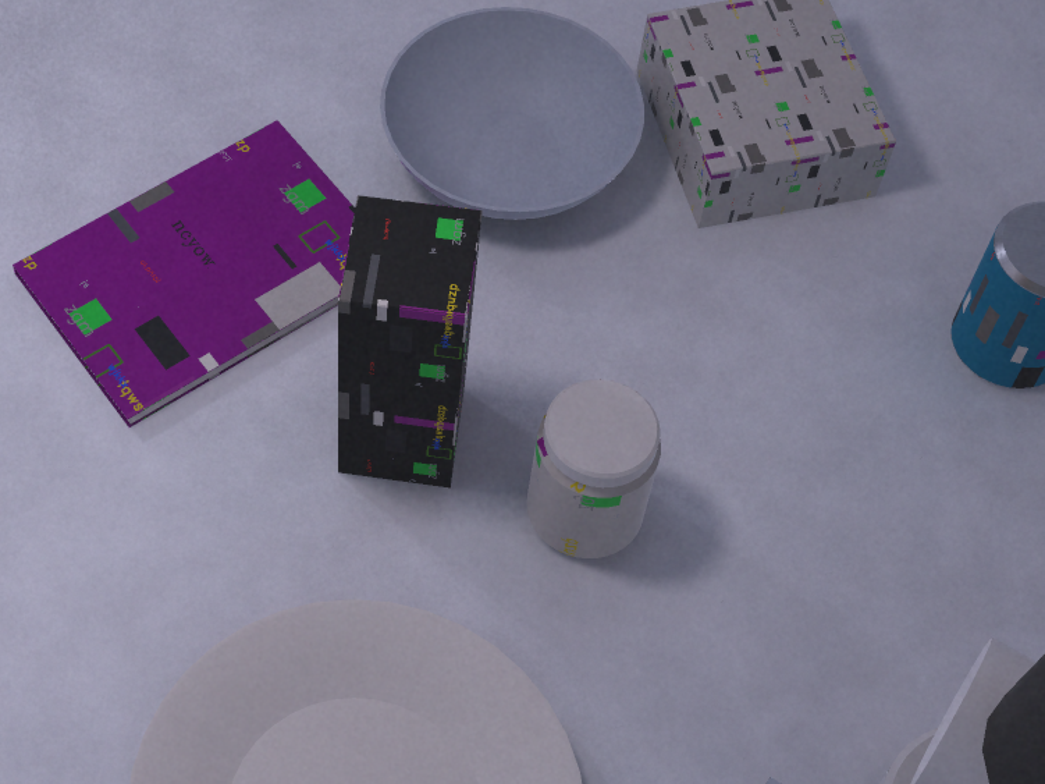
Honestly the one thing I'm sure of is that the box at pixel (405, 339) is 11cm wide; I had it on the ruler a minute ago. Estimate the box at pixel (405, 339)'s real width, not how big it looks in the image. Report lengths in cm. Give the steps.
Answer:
Physical span ≈ 11.0 cm (your figure)
So the width is 11.0 cm.
